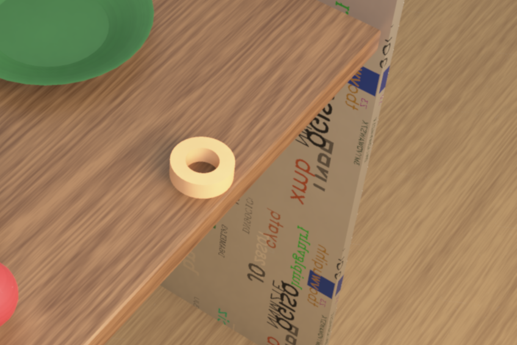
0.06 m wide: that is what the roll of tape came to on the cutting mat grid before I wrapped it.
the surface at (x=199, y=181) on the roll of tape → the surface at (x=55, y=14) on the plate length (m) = 0.28
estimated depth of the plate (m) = 1.39
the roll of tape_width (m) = 0.06
